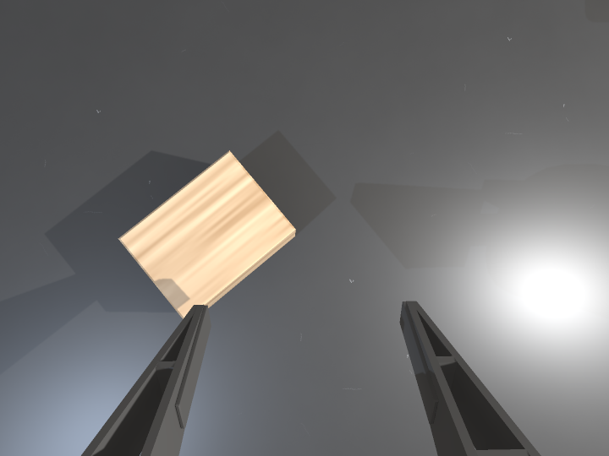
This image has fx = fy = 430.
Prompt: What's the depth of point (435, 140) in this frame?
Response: approx. 288 millimetres

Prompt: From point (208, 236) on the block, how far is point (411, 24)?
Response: approx. 204 millimetres

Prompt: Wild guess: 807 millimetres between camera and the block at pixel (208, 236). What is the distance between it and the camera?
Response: approx. 229 millimetres

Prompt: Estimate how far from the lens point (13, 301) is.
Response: approx. 269 millimetres

